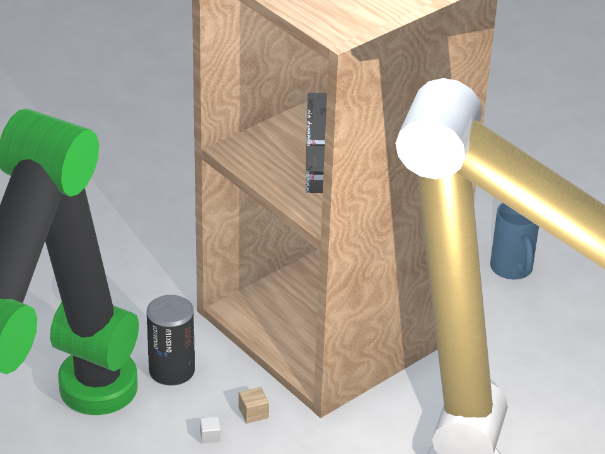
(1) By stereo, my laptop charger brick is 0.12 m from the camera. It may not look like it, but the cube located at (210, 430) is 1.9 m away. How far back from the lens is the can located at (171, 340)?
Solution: Approximately 1.9 m
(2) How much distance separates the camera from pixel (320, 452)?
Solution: Approximately 1.9 m
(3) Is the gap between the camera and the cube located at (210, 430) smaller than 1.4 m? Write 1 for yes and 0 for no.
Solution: 0
